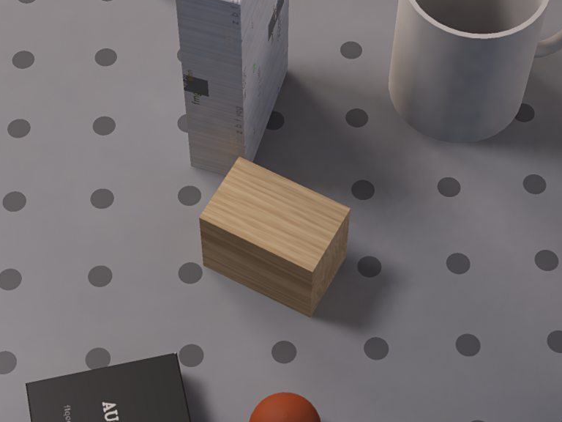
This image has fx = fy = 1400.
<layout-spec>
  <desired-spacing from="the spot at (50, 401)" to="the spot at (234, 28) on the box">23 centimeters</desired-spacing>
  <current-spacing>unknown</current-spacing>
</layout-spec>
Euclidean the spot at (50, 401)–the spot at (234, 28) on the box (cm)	22.3
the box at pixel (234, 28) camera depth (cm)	73.1
